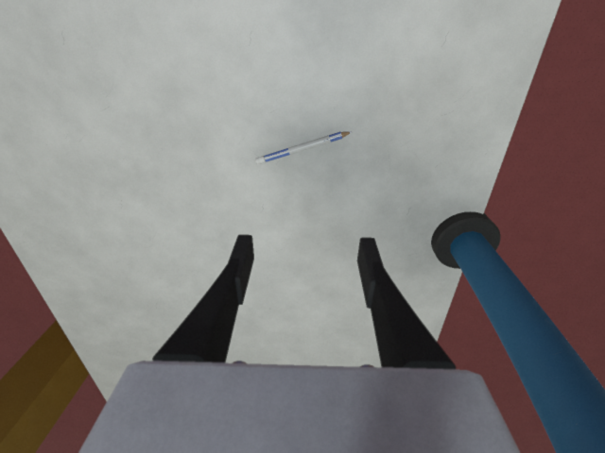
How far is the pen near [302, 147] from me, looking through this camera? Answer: 38.2 centimetres.
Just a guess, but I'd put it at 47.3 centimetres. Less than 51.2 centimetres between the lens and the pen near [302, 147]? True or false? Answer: True.
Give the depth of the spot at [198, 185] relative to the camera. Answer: The spot at [198, 185] sits about 42.5 centimetres away.
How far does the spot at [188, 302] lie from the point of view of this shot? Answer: 54.9 centimetres from the camera.
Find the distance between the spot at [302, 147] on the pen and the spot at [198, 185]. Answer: Just about 15.8 centimetres.
